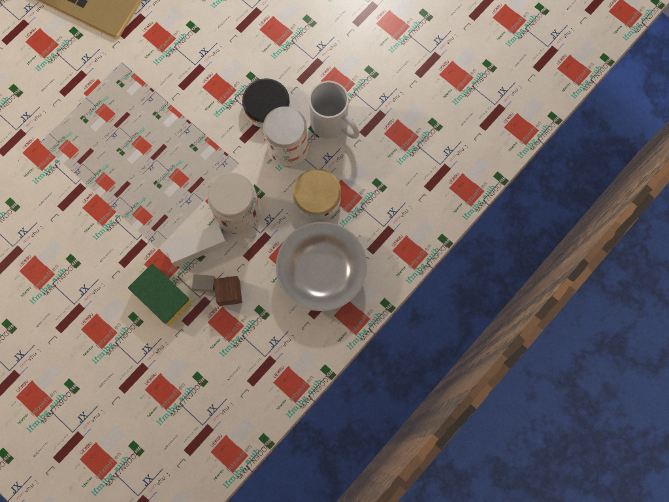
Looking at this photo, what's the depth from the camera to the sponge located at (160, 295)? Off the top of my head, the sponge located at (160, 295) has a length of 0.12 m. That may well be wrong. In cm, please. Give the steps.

Real span ≈ 9.7 cm
Edges: (139, 275), (180, 314)
Span in the image = √((180 - 139)² + (314 - 275)²) = 57 px
Focal length ≈ 890 px
Depth = focal length · real span / span in the image = 890 · 9.7 / 57 = 151.5 cm
